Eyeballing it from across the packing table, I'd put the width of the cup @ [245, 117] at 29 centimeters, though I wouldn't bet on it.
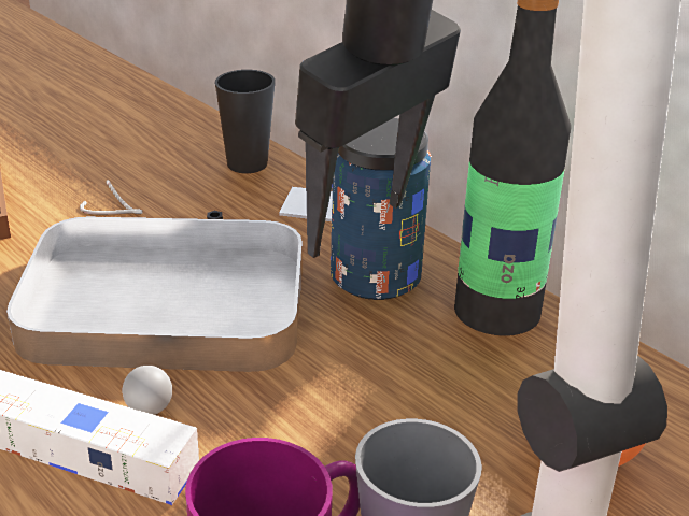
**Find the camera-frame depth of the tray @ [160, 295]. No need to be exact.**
96 centimeters

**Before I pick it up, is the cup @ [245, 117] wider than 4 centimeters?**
Yep

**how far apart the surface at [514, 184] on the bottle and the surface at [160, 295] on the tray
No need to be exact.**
34 centimeters

